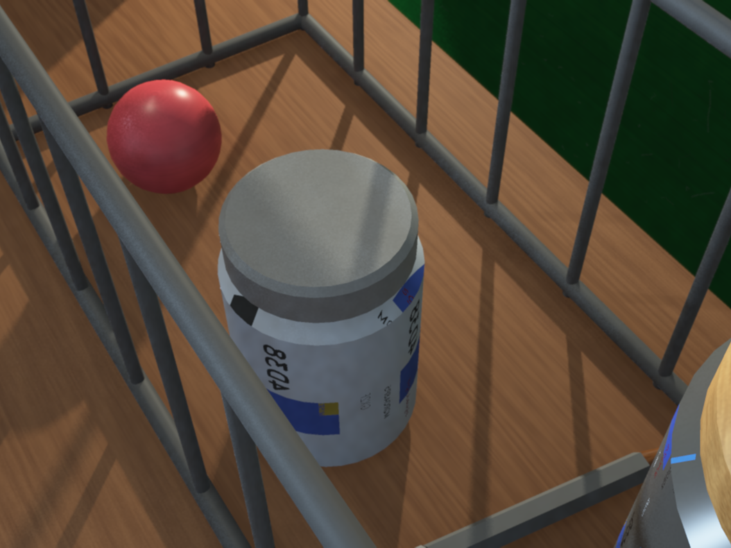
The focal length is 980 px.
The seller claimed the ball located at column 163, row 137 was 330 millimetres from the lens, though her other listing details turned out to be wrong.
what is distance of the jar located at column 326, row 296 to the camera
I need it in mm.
254 millimetres

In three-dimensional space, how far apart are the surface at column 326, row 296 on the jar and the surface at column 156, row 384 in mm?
118 millimetres

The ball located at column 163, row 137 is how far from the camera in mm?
372 millimetres

